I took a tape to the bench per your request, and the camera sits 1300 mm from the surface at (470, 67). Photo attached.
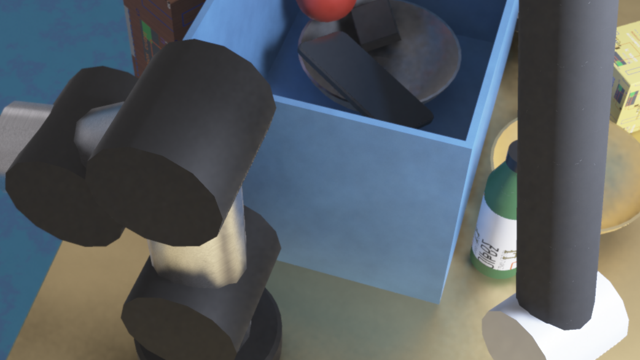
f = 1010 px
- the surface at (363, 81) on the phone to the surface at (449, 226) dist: 259 mm
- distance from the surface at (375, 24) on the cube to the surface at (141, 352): 511 mm
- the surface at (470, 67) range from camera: 1300 mm
